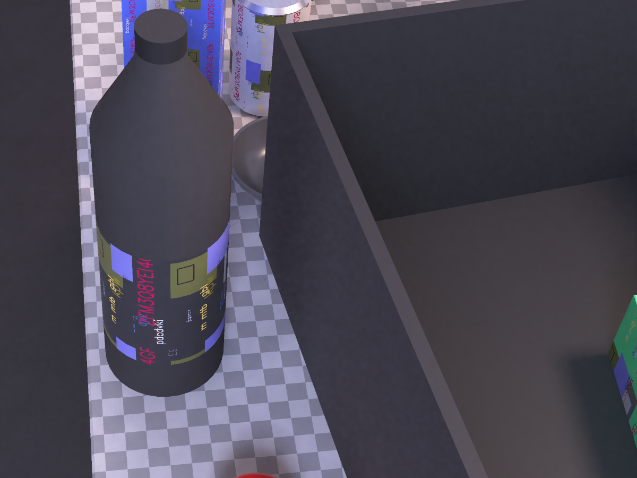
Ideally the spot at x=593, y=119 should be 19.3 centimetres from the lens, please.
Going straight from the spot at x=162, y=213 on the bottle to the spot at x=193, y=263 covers 5.7 centimetres.
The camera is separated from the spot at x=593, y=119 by 104.1 centimetres.
